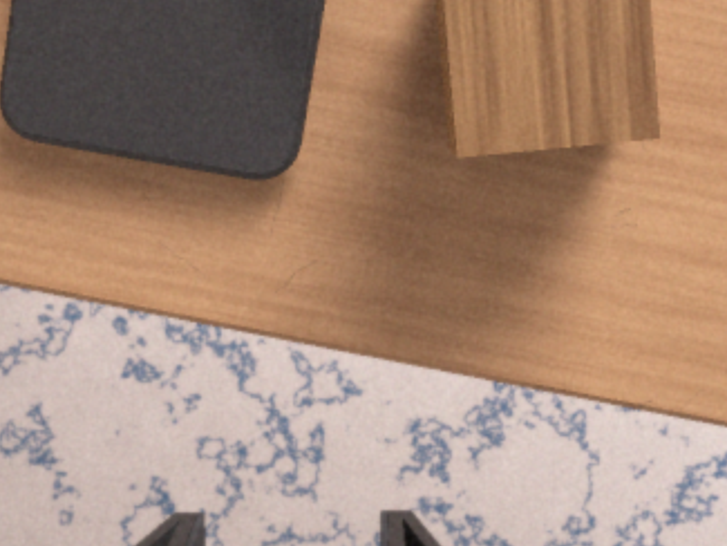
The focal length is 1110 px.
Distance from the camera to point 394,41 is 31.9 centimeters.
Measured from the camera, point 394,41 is 31.9 centimeters away.
